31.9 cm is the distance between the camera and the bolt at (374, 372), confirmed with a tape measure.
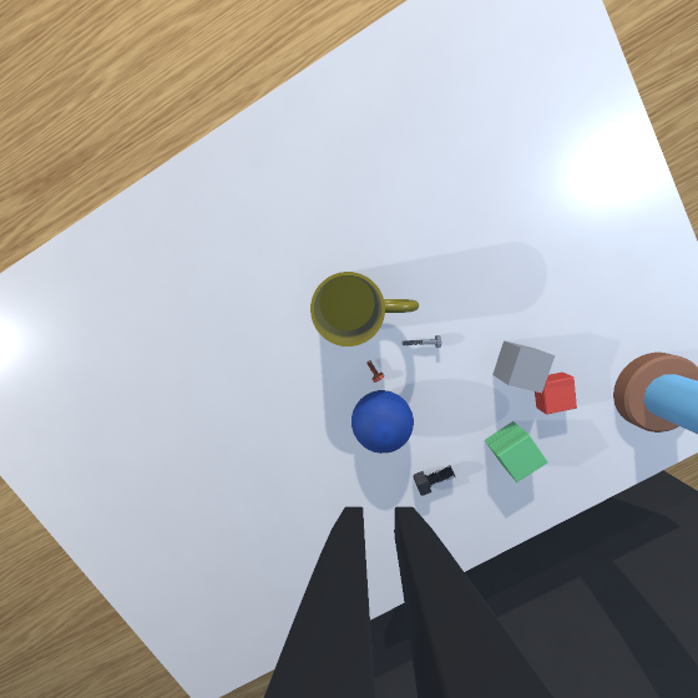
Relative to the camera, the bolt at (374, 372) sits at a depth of 31.9 cm.
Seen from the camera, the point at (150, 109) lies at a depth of 75.7 cm.
